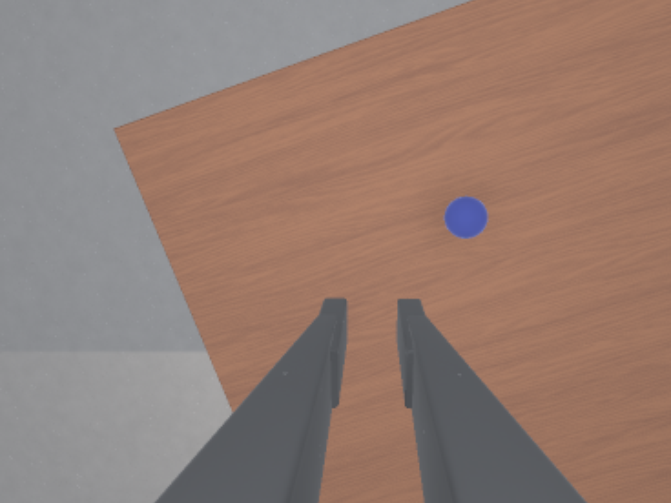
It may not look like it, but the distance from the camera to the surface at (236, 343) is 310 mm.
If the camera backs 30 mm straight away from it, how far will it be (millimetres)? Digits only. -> 340
